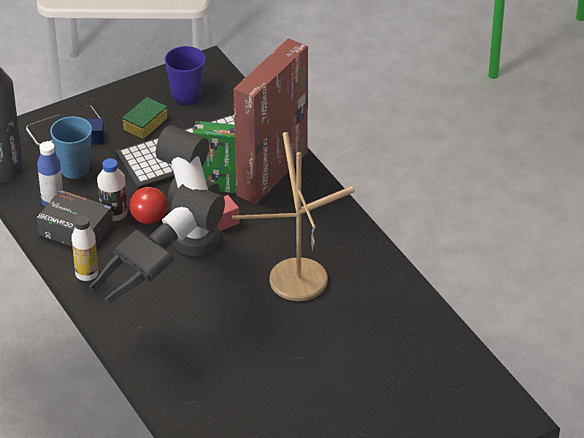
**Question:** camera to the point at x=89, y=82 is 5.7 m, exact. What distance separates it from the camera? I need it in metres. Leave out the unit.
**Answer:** 5.7

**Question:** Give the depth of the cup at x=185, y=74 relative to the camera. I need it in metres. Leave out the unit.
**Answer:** 4.48

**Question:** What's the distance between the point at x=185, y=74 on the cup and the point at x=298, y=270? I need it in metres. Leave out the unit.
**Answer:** 0.61

